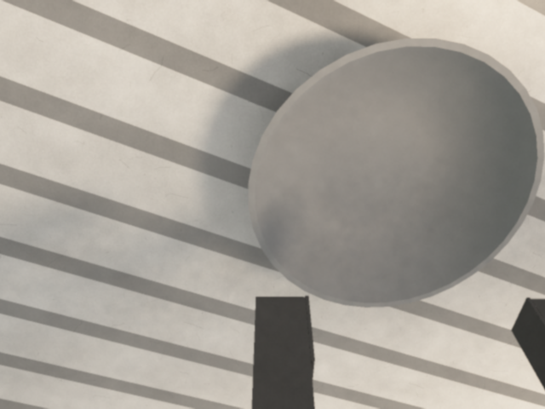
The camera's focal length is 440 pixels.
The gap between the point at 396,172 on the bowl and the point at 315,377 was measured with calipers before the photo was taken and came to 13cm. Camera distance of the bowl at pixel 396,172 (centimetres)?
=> The camera is 18.8cm from the bowl at pixel 396,172.
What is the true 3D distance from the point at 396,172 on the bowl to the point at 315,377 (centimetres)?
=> According to the information above, 13cm.
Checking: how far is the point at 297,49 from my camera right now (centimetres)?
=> It's 16.5cm away.
